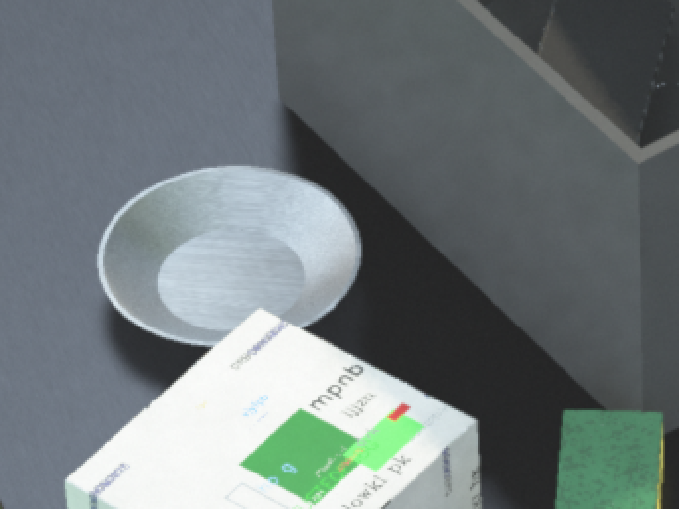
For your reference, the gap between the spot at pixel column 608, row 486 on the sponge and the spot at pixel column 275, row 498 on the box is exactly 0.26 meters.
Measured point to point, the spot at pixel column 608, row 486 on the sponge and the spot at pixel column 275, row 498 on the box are 0.26 meters apart.
